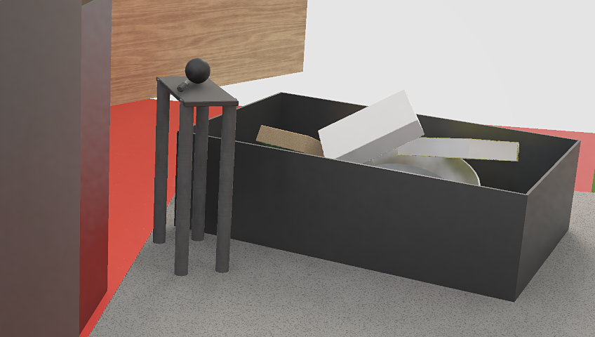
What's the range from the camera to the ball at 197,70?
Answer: 169 centimetres
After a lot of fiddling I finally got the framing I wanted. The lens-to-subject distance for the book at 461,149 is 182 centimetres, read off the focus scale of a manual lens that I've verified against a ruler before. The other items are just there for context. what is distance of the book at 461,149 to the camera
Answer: 182 centimetres
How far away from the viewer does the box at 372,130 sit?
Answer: 183 centimetres
